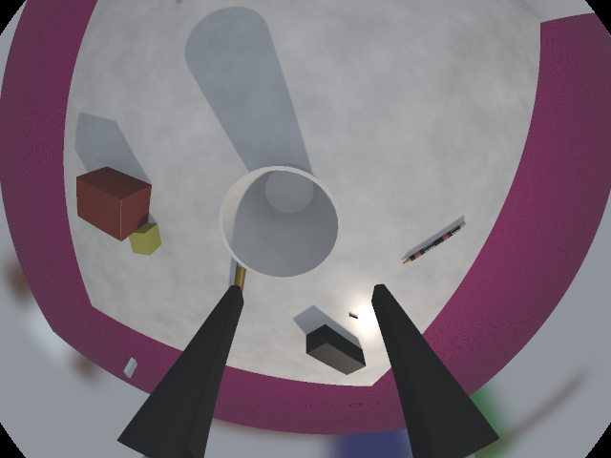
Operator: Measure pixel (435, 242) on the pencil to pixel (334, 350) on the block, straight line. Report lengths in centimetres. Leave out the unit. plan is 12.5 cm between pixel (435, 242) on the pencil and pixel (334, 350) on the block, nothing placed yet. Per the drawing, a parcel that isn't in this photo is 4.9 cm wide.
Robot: 23
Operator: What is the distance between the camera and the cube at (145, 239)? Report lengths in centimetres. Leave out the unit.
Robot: 25.2
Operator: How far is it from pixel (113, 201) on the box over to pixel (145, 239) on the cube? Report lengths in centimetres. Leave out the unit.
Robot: 7.4
